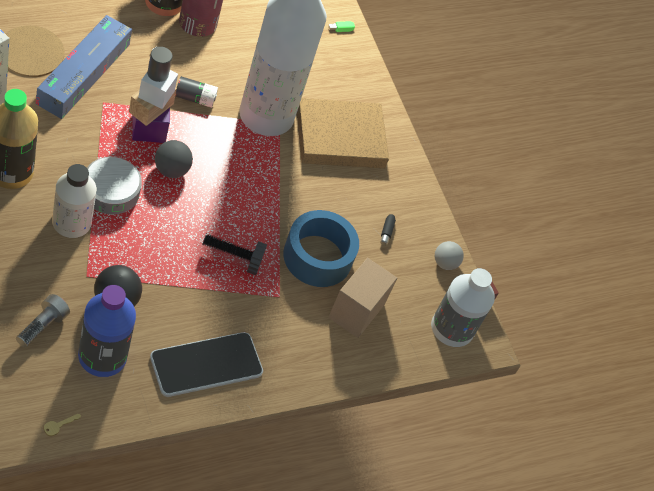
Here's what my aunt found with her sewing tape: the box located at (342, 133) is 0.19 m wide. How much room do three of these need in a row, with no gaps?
0.57 m.
